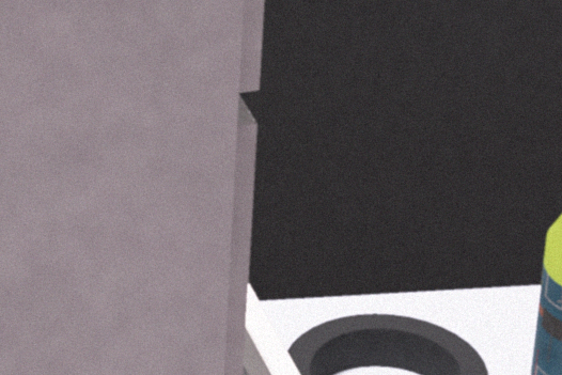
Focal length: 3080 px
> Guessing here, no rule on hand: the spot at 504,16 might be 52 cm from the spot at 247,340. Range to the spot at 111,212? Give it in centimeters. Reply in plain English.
It's 101.4 cm away.
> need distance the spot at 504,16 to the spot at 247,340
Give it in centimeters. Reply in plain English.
43.7 cm
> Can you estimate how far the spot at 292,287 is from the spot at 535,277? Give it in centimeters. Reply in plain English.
It's about 15 cm.
